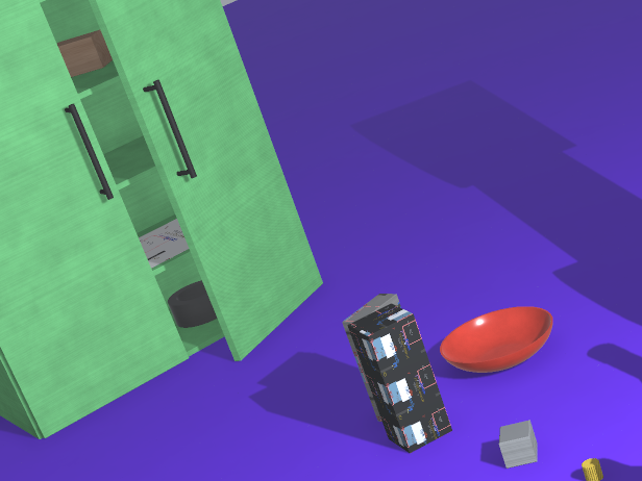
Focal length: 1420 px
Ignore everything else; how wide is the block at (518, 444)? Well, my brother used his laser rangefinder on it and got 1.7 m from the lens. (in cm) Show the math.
Distance from the camera ≈ 170.0 cm (from the question)
Edge pixels: (500, 448), (535, 440)
Span in pixels = √((535 − 500)² + (448 − 440)²) = 36 px
Real span = distance from the camera × span in pixels ÷ focal length = 170.0 × 36 ÷ 1420 = 4.3 cm
